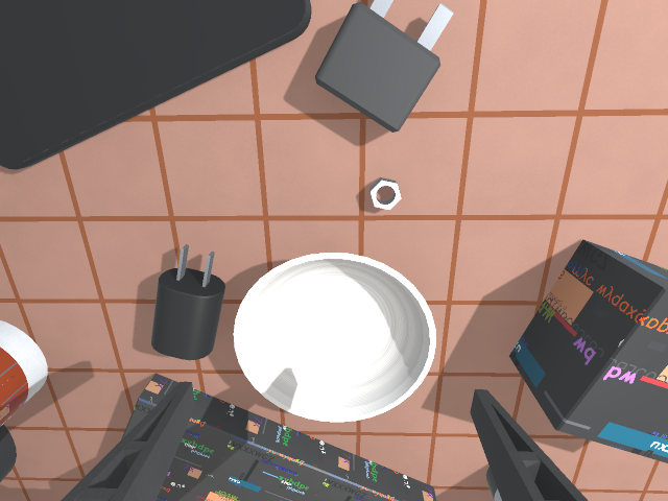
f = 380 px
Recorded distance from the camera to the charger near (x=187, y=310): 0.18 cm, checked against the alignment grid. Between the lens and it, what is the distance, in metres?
It looks closer to 0.181 meters, so I'd double-check that 0.18 cm.
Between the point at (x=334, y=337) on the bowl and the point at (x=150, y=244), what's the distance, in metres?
0.108 meters
